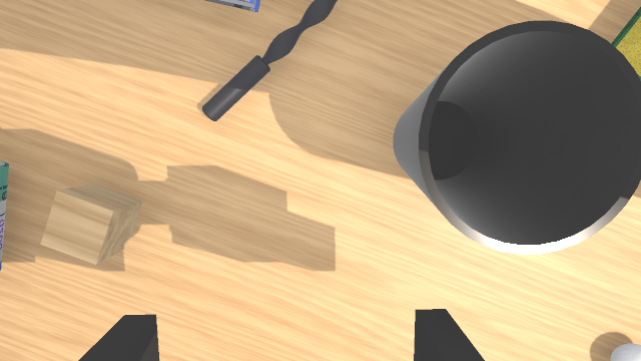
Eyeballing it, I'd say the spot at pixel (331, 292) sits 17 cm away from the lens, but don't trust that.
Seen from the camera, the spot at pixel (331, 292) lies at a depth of 21.2 cm.
